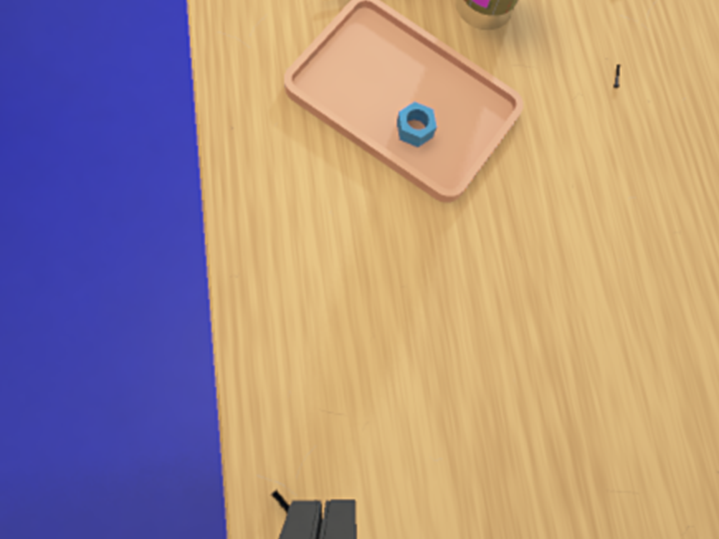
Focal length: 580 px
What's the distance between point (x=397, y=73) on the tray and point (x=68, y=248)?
1.086 meters
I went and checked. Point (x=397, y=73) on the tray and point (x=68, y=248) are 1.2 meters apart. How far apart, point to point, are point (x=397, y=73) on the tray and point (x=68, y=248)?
1.2 meters
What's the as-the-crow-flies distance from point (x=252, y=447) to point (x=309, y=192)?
0.197 meters
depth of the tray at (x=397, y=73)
0.501 meters
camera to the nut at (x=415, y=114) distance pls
0.48 meters
